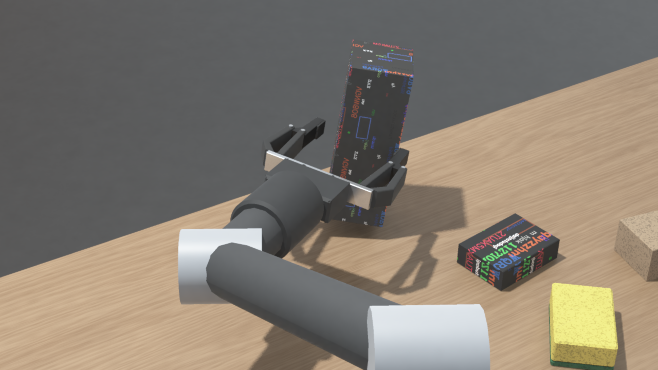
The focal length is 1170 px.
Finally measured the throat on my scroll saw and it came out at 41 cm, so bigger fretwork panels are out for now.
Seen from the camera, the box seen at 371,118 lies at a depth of 126.6 cm.
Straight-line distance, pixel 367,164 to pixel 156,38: 253.5 cm.
